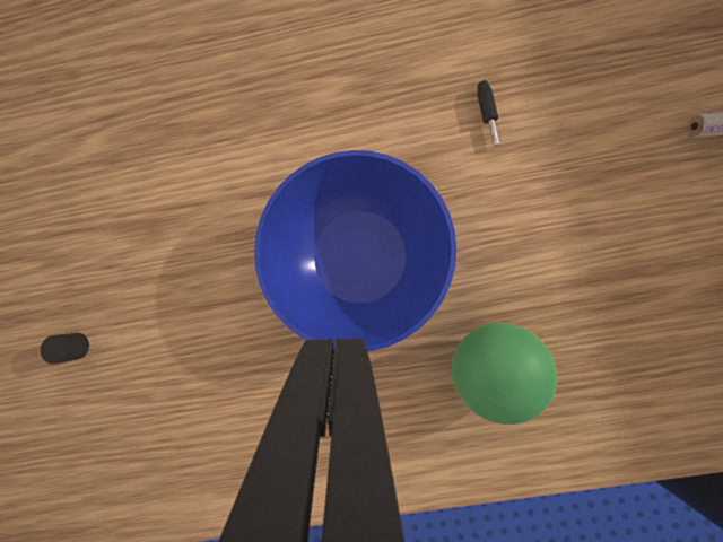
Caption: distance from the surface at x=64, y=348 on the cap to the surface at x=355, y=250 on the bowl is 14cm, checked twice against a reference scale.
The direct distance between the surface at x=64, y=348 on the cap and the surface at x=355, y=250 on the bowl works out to 14cm.
